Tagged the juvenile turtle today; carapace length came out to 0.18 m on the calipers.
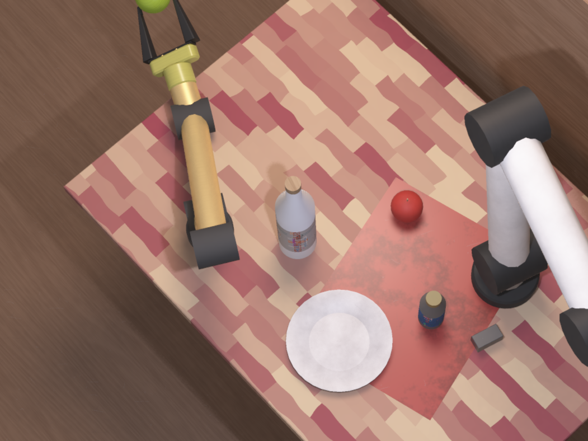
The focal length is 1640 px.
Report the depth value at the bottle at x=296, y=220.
3.08 m
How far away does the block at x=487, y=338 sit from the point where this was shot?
3.17 m
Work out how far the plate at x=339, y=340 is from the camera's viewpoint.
3.2 m
